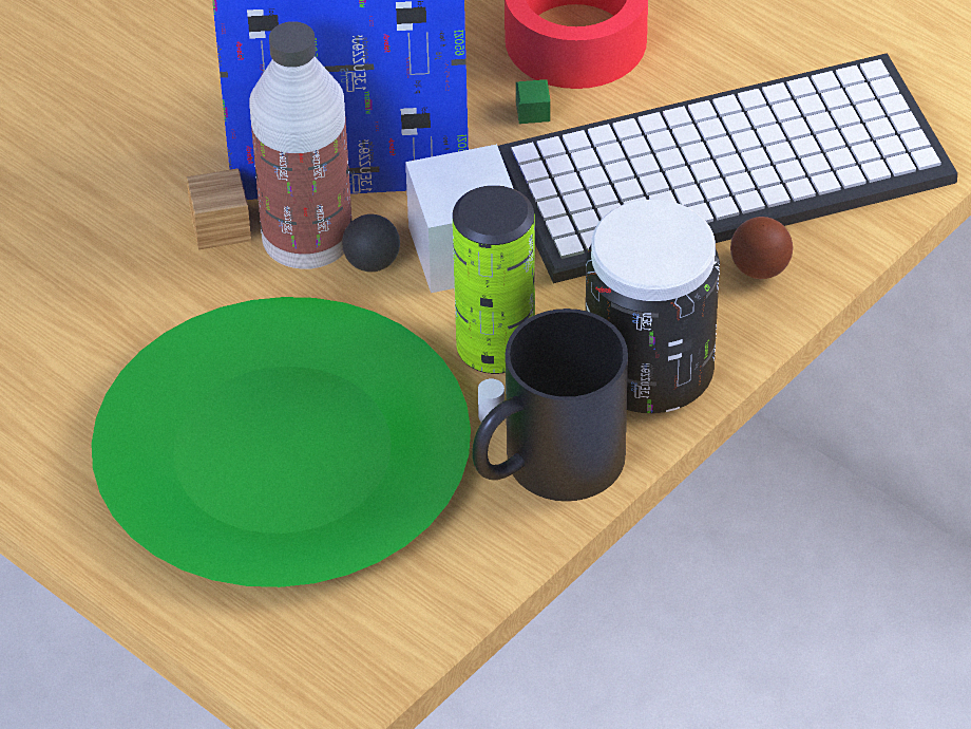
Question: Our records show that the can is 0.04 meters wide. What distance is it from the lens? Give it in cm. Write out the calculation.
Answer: True size: about 4.0 cm (given)
Edge pixels: (454, 280), (535, 278)
Size in the image = sqrt((535 - 454)^2 + (280 - 278)^2) = 81 px
Focal length: about 3350 px
Depth = focal length * true size / size in the image = 3350 * 4.0 / 81 = 165.4 cm
